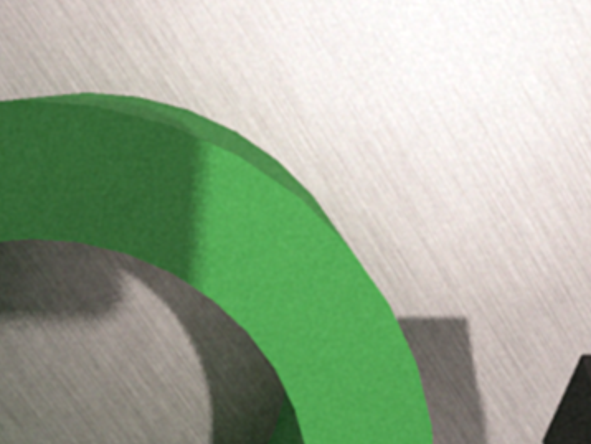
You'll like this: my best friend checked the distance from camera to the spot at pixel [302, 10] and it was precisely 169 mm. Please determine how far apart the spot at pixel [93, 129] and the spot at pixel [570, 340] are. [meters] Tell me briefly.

It comes to 0.127 m.

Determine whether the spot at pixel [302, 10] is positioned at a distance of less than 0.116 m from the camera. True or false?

False.

